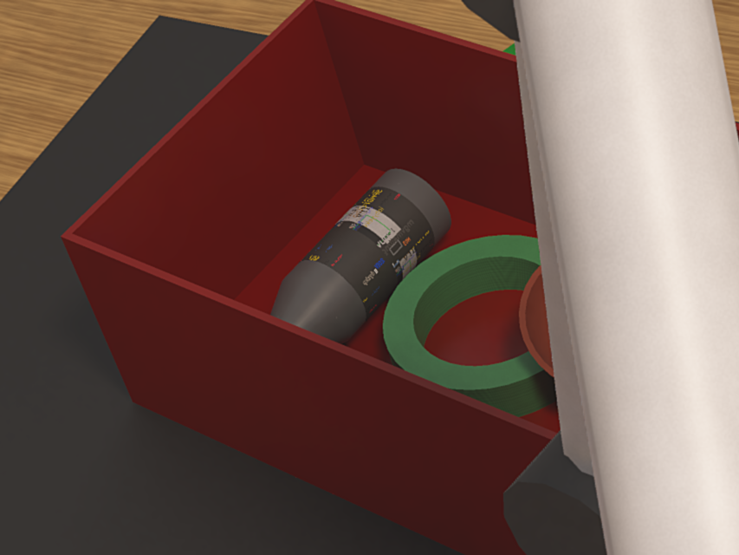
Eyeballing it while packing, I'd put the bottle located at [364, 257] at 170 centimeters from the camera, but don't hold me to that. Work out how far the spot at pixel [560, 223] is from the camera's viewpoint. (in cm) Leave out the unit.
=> 62.8
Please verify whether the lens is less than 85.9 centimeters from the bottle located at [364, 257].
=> Nope.
